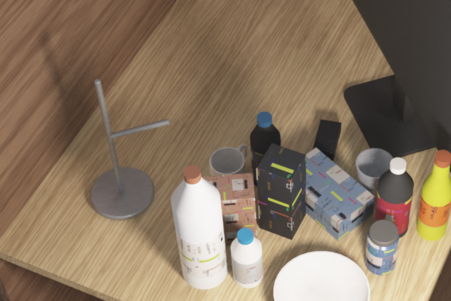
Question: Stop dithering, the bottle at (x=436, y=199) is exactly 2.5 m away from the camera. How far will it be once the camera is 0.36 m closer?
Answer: 2.14 m

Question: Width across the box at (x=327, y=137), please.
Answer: approximately 0.06 m

